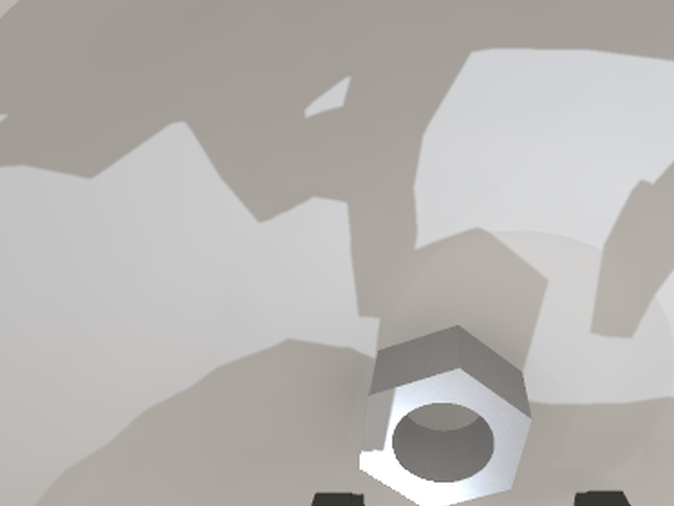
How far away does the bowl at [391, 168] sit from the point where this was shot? 10.1 centimeters
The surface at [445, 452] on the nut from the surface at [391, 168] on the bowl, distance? 6.4 centimeters
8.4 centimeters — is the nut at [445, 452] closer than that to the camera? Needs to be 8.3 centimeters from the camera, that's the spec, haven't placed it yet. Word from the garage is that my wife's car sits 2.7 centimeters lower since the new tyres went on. nope
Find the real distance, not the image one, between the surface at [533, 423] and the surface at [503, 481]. 1.9 centimeters
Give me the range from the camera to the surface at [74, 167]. 7 centimeters
